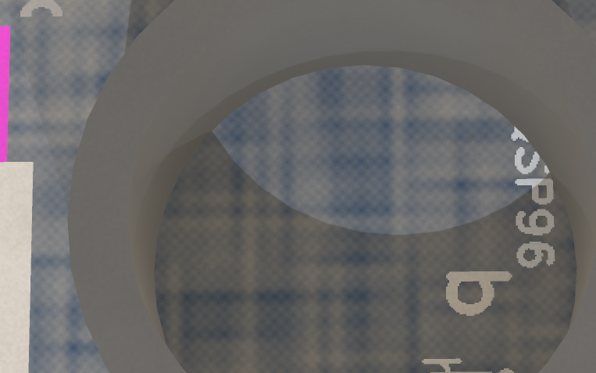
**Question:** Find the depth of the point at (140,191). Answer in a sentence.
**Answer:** It's about 441mm away.

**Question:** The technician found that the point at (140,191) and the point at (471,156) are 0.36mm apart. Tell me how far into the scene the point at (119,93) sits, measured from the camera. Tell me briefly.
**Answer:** Looks like 432mm.

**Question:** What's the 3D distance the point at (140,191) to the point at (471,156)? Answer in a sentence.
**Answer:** About 68mm, going by the photo. Is 0.36mm a typo?

